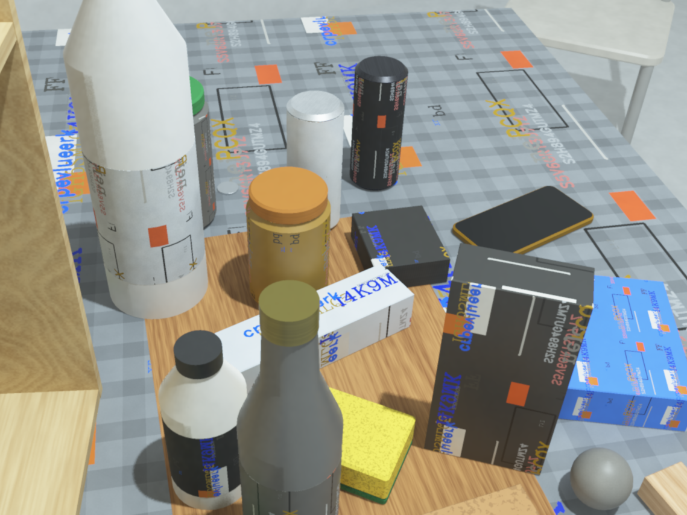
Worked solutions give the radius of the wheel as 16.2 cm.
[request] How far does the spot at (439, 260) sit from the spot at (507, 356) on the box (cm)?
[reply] Roughly 21.8 cm.
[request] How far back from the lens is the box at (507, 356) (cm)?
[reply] About 53.6 cm from the camera.
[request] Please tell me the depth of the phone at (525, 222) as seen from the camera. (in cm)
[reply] 82.8 cm, roughly.
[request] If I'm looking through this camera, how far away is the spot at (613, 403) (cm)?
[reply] The camera is 62.7 cm from the spot at (613, 403).
